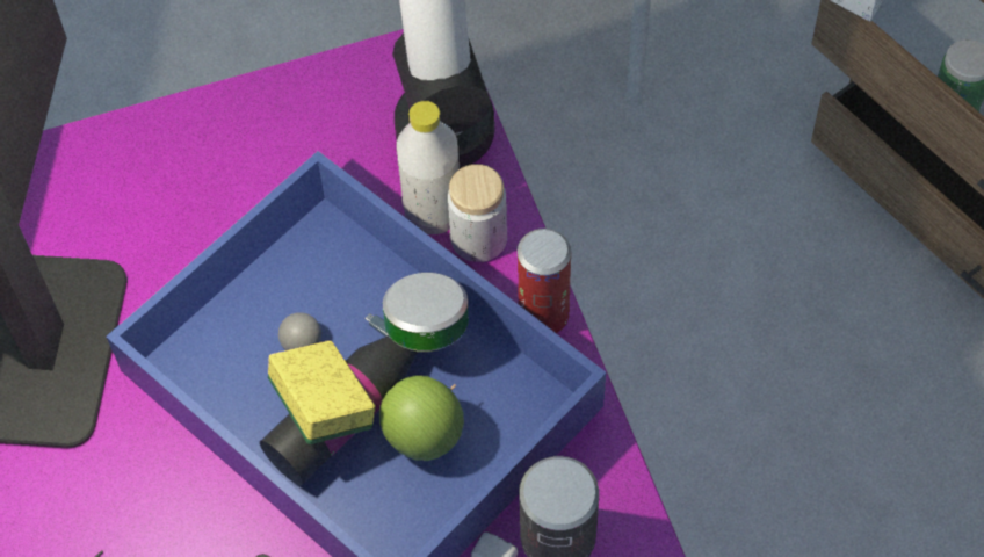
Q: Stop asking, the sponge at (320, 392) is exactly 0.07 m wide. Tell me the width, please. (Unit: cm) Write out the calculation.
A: Physical size ~ 7.0 cm (given)
Answer: 7.0 cm
